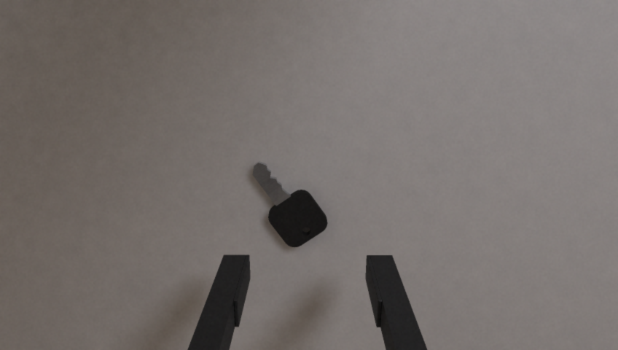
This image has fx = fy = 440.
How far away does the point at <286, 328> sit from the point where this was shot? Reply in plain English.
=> Relative to the camera, the point at <286, 328> sits at a depth of 21.6 cm.
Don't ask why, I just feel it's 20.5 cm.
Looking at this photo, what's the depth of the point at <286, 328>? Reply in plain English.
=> The camera is separated from the point at <286, 328> by 21.6 cm.
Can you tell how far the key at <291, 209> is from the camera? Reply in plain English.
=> Along the camera's viewing axis, the key at <291, 209> is 19.5 cm out.
